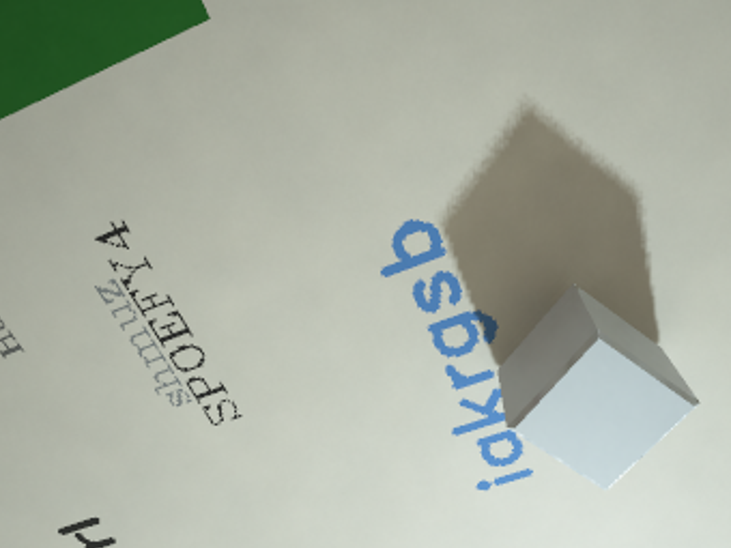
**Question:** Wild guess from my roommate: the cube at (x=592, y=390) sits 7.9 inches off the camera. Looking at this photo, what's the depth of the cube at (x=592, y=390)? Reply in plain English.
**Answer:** Close to 5.9 inches.

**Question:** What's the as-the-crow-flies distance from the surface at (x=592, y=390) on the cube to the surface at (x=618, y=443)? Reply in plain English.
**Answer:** Close to 0.7 inches.

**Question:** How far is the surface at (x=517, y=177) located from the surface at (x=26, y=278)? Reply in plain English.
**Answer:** Approximately 5.6 inches.

